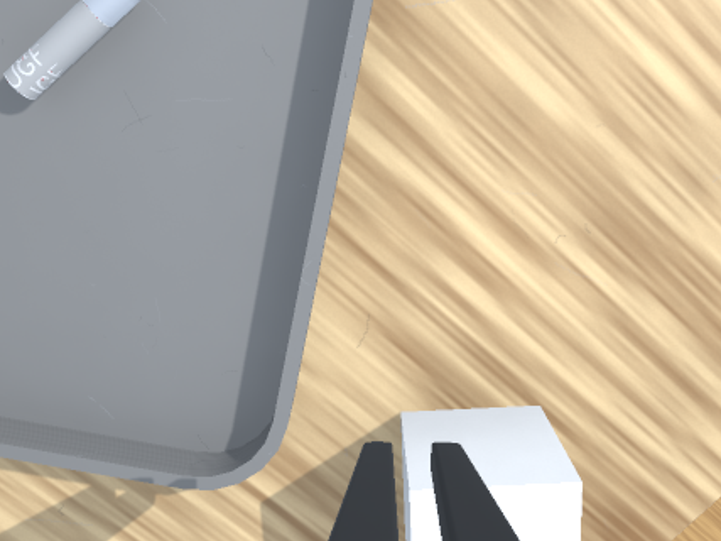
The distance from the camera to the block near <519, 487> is 19.4 centimetres.
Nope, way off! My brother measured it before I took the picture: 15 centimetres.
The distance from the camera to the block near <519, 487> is 15 centimetres.
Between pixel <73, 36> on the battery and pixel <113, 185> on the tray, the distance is 3.5 centimetres.
